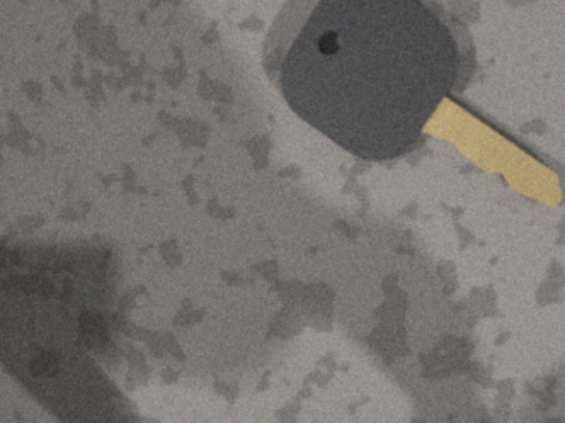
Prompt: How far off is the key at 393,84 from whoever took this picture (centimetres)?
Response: Approximately 10.8 centimetres.

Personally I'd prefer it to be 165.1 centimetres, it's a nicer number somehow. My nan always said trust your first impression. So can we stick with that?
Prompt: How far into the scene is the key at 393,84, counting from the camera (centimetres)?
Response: Approximately 10.8 centimetres.

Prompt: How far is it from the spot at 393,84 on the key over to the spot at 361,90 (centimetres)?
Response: Approximately 0.5 centimetres.

